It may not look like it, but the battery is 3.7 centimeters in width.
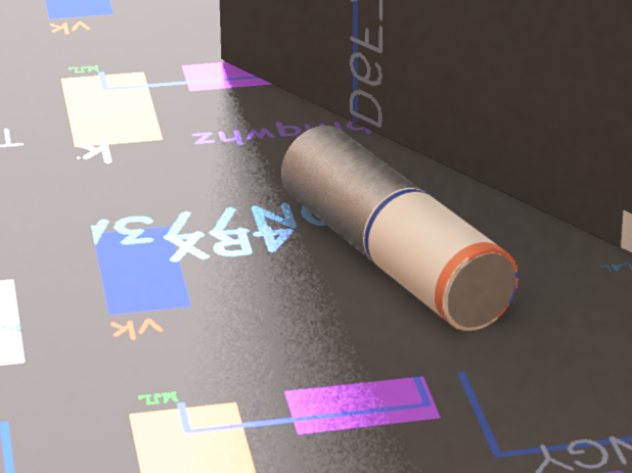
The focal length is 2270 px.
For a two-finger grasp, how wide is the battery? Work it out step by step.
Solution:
Real size ≈ 3.7 cm (as stated)
There's nothing to calculate: the width is 3.7 cm.
